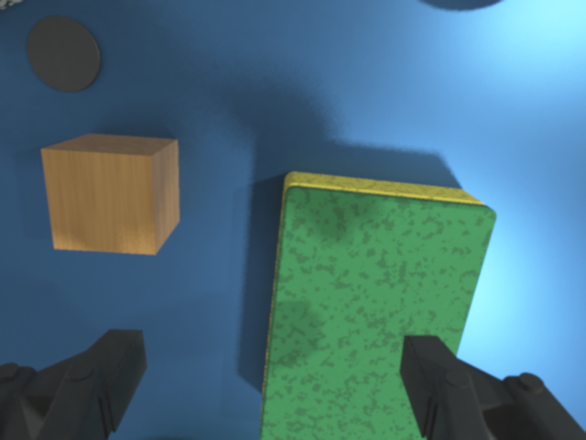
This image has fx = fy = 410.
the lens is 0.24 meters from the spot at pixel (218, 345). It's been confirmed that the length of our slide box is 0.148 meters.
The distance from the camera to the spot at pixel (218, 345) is 0.24 meters.
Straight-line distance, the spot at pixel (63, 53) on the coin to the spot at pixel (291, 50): 0.101 meters.
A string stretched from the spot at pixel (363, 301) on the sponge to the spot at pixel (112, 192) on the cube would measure 0.119 meters.
